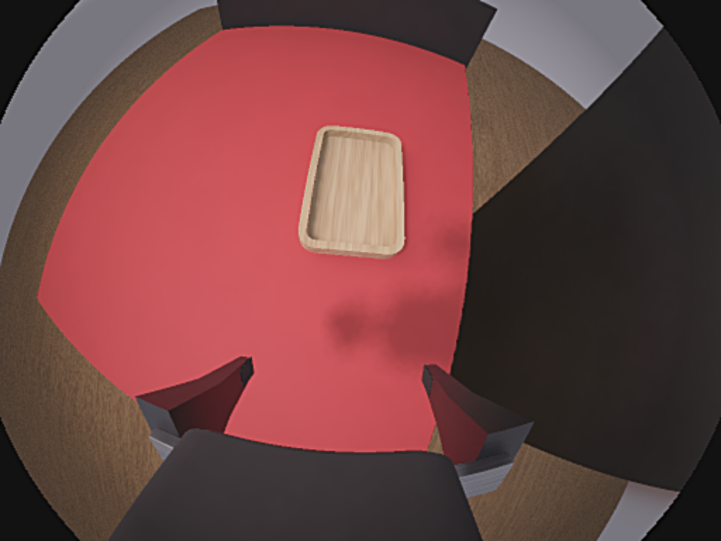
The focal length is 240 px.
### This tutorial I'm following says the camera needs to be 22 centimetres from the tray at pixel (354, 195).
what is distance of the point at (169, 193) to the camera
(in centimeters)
Approx. 23.3 centimeters.

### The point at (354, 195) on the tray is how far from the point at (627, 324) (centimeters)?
Approx. 51.2 centimeters.

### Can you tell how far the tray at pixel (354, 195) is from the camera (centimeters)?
Approx. 25.9 centimeters.

